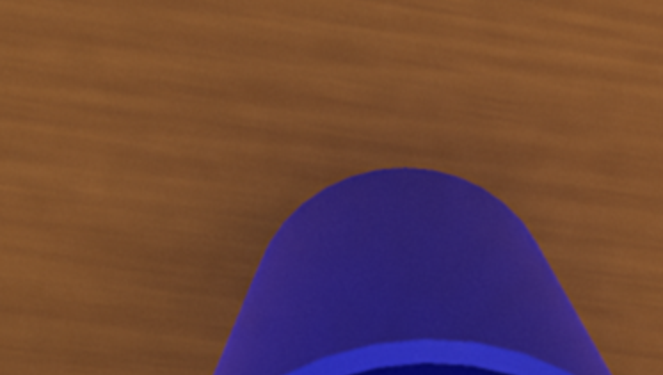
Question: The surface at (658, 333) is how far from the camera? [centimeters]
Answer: 20.4 cm

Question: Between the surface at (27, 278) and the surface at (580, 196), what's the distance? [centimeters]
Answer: 12.5 cm

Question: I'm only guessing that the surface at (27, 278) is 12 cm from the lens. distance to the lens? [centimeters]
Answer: 20.9 cm

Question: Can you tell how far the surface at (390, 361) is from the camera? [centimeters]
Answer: 10.5 cm

